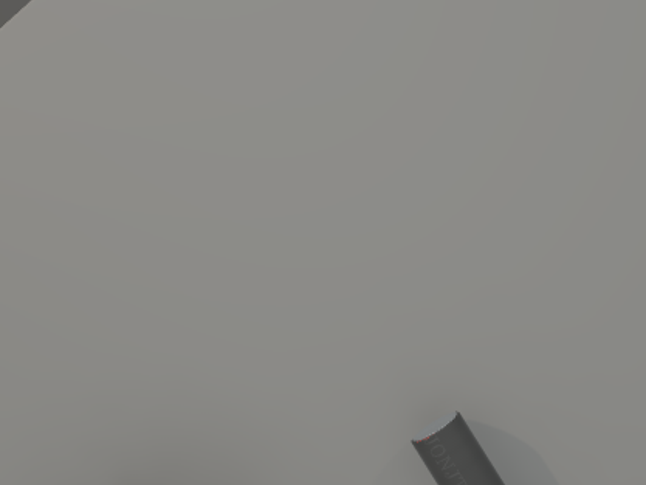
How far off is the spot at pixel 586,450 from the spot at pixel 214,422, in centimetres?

9.7

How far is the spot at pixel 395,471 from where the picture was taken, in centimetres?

19.6

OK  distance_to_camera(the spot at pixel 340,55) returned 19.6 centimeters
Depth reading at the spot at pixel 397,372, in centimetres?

19.1

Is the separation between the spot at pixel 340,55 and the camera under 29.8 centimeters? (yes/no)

Yes.

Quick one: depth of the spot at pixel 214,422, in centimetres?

19.6

